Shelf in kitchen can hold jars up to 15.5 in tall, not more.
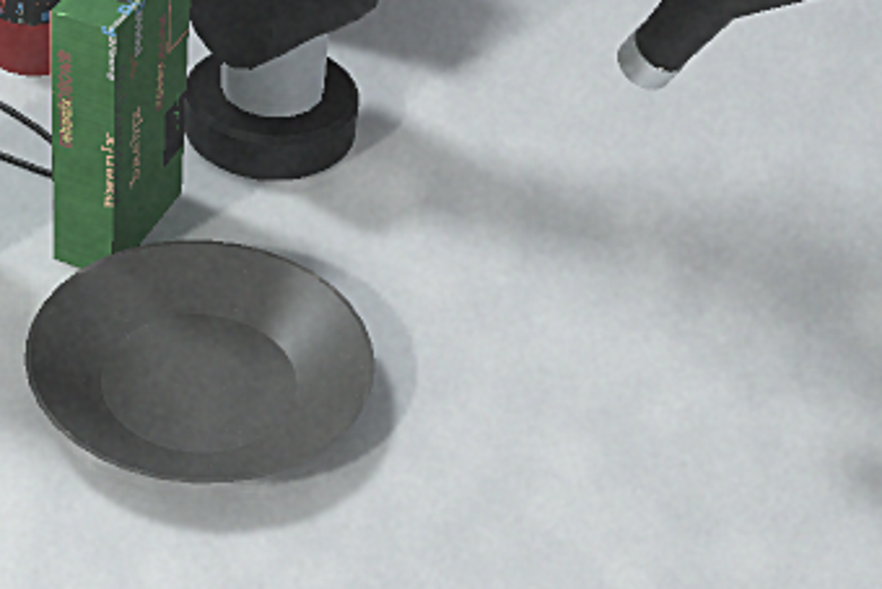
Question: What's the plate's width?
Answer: Approximately 7.2 in

